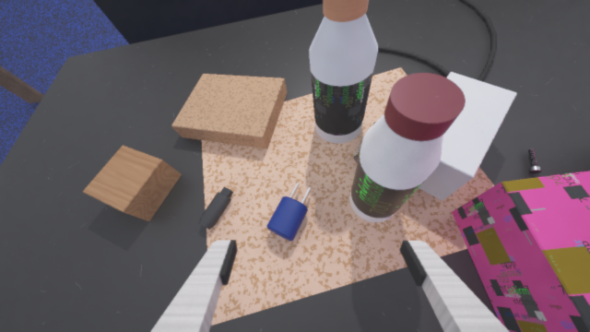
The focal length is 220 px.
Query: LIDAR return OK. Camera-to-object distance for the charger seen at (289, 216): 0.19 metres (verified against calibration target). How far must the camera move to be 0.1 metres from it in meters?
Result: 0.09 metres.
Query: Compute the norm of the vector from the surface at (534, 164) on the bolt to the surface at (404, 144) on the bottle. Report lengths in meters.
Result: Roughly 0.19 metres.
